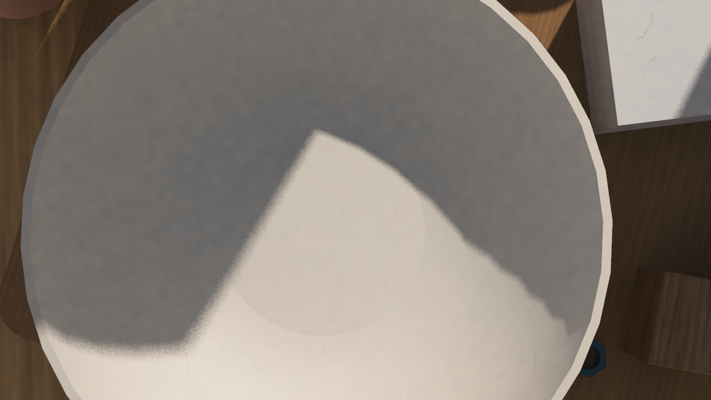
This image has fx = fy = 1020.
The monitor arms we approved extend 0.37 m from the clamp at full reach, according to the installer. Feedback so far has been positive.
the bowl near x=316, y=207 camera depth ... 0.38 m
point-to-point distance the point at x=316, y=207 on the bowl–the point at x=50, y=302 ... 0.1 m
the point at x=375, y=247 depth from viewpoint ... 0.38 m
